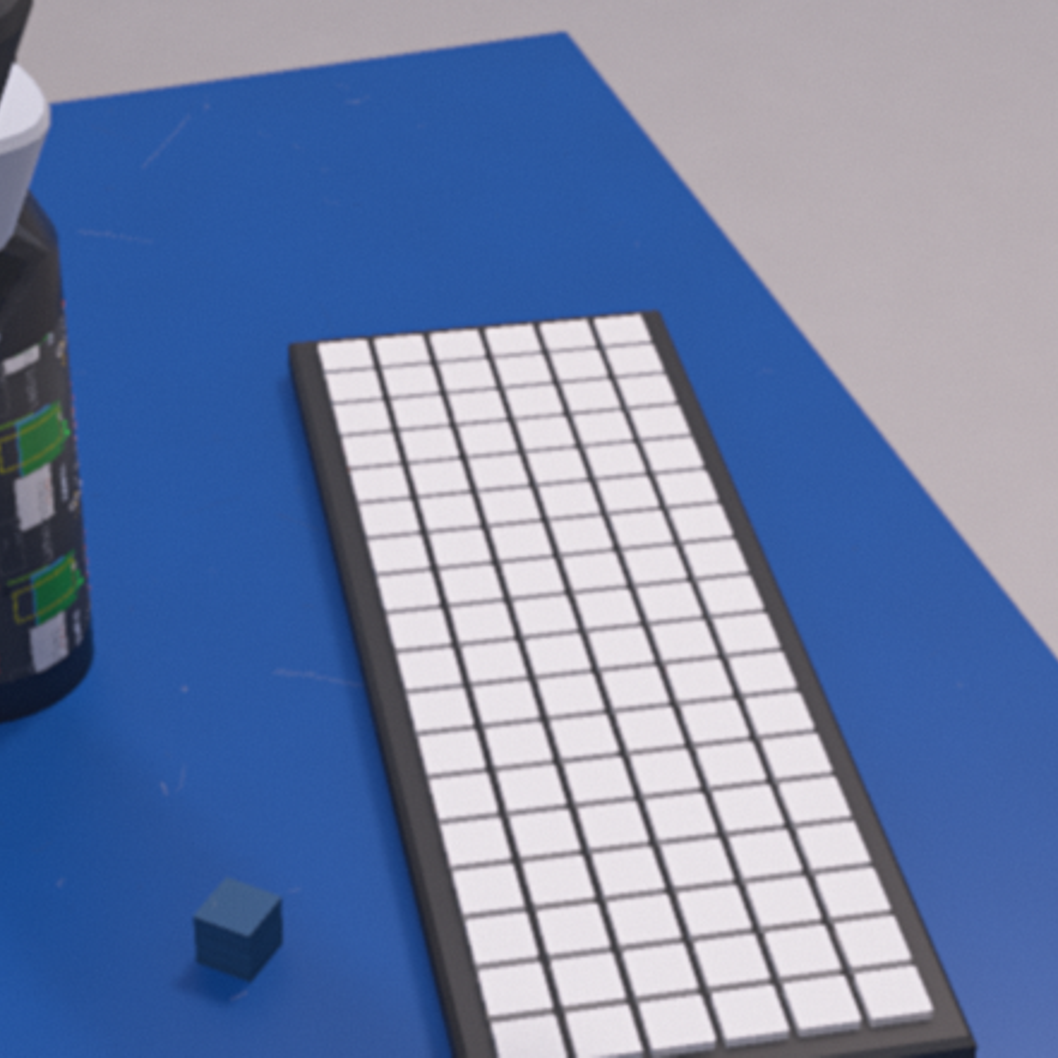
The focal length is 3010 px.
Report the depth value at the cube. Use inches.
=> 30.8 in.
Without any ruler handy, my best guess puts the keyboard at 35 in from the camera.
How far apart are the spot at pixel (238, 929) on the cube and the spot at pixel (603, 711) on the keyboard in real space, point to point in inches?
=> 5.2 in.
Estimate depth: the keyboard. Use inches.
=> 33.9 in.
